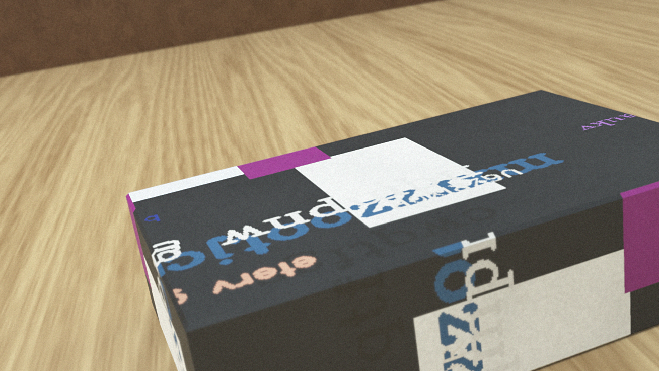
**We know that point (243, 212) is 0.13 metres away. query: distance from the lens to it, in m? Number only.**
0.13

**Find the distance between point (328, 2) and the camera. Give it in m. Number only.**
0.478

